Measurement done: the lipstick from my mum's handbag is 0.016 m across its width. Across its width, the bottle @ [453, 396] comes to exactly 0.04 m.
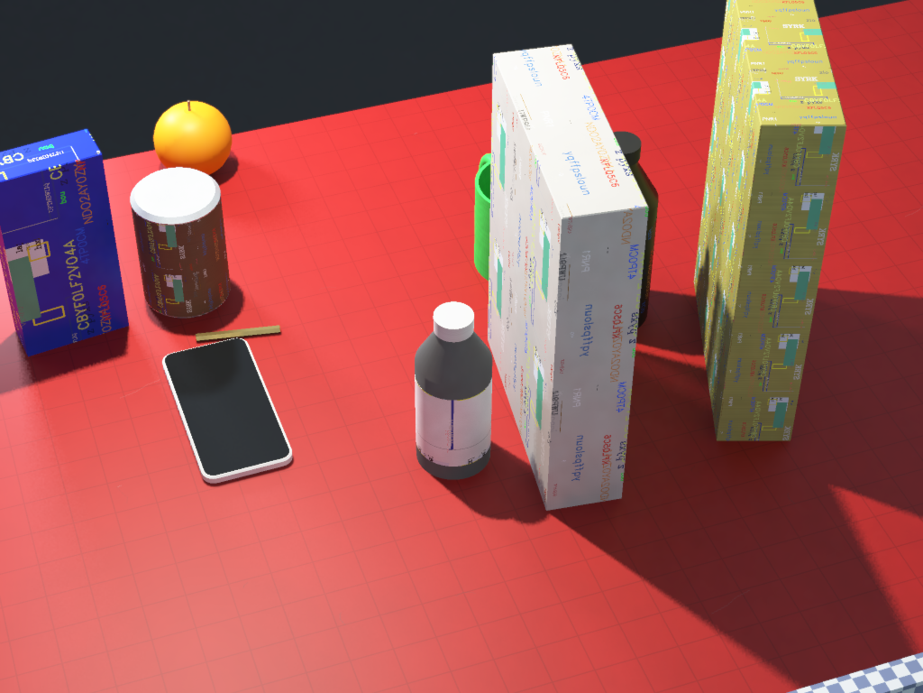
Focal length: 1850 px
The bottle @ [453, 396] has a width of 0.04 m.
